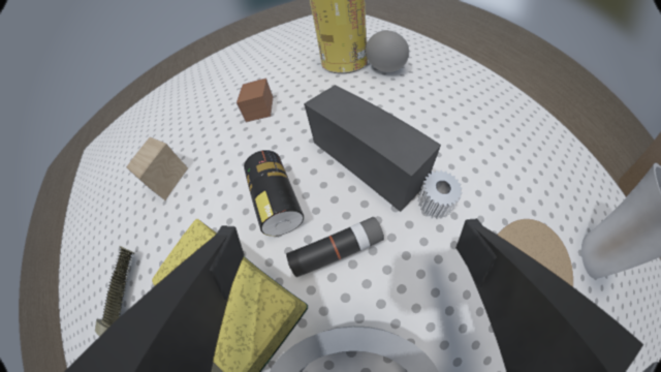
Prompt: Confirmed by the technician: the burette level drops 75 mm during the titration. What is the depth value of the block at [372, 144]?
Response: 145 mm

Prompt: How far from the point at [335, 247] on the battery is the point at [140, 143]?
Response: 352 mm

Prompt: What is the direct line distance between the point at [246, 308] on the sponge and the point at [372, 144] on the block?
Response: 126 mm

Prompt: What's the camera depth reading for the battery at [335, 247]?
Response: 143 mm

